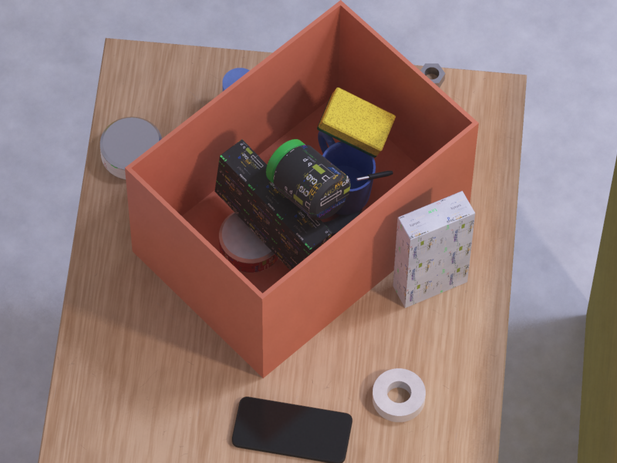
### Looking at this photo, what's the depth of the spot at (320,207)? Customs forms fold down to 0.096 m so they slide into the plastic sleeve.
3.79 m

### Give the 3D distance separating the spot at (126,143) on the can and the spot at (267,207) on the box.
0.27 m

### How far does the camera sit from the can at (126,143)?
4.02 m

